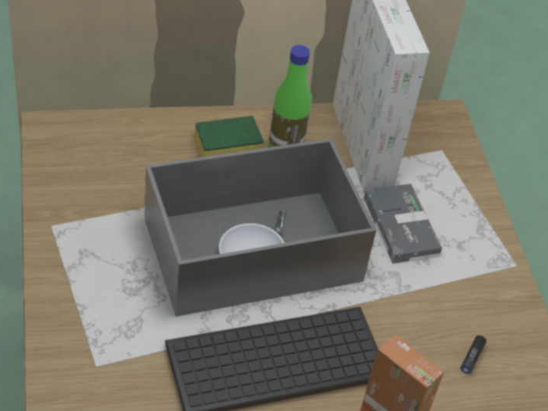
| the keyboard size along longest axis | 0.3 m. |
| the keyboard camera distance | 1.59 m. |
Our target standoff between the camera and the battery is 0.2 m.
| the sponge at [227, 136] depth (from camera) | 1.86 m. |
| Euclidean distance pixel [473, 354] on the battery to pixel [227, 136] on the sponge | 0.56 m. |
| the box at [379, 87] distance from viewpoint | 1.73 m. |
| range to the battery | 1.64 m. |
